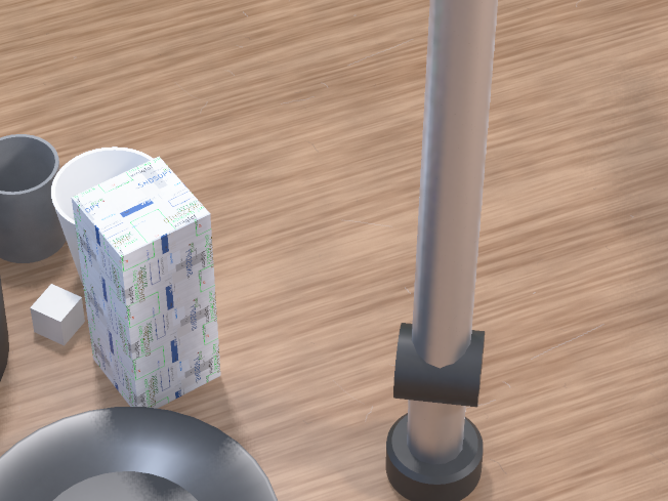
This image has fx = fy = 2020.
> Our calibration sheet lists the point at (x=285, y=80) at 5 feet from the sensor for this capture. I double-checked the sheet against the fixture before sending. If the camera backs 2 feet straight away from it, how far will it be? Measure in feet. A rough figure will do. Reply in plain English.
It works out to 7 feet.
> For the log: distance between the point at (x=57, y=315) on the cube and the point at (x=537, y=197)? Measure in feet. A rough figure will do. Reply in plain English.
I get 1 foot.
